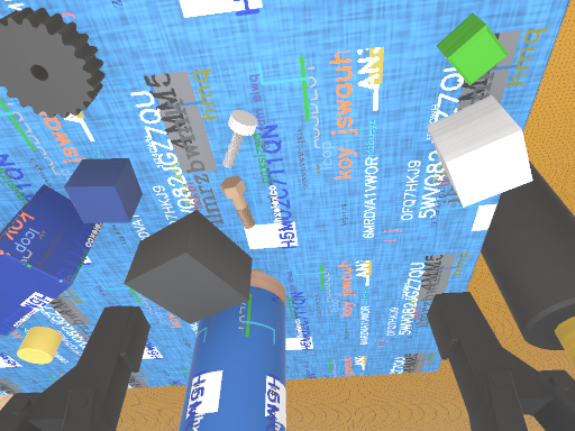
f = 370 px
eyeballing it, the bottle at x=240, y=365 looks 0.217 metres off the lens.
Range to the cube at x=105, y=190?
Estimated at 0.199 metres.
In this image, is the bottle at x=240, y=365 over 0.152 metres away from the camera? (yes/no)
yes
